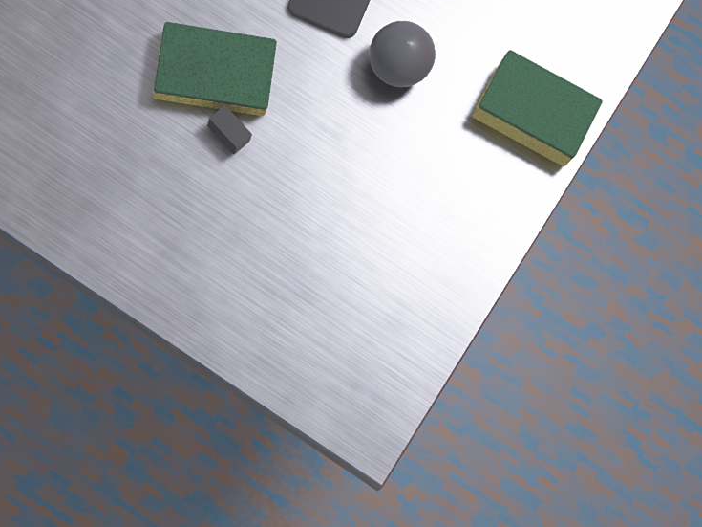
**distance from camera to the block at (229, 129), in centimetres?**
182 cm.

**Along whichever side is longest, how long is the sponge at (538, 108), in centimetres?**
11 cm.

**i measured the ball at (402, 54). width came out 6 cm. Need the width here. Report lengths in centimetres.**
6 cm.

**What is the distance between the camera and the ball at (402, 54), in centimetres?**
168 cm.

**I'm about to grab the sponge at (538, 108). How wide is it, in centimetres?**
7 cm.

